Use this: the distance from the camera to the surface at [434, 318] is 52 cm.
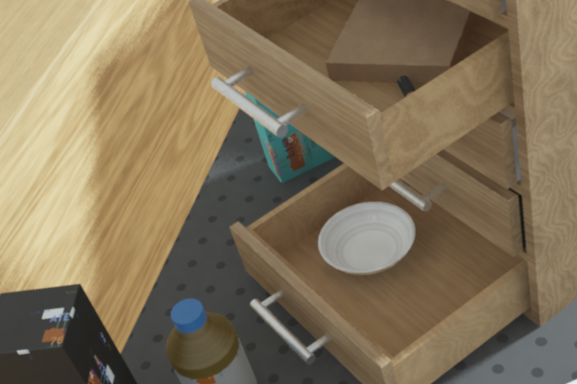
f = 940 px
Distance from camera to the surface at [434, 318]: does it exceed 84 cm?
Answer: No.
